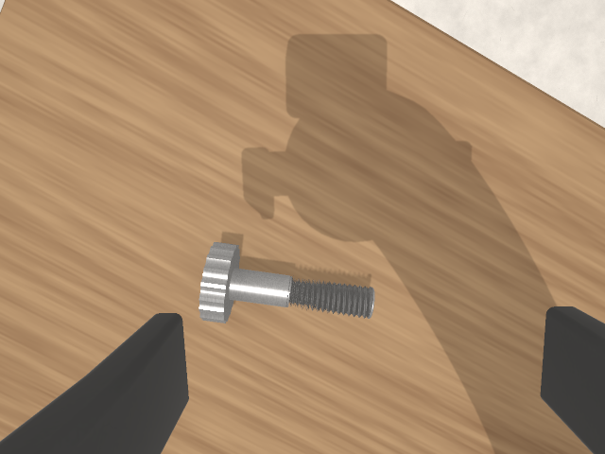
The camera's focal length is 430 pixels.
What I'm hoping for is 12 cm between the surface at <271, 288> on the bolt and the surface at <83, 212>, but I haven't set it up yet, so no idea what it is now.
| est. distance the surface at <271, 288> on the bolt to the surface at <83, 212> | 14 cm |
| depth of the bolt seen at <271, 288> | 25 cm |
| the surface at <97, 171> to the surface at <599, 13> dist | 103 cm |
